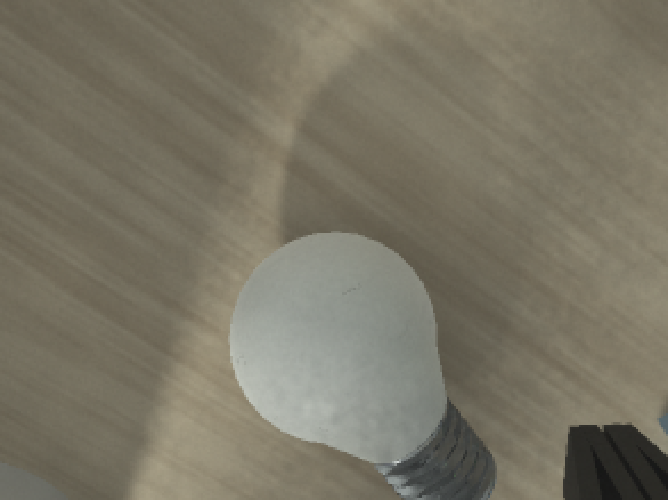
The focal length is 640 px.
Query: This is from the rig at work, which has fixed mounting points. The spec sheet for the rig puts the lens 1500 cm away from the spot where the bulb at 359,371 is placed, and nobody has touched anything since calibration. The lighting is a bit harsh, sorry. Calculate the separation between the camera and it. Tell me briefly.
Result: I think there's been a mix-up: it looks like 8.8 cm, not 1500 cm.
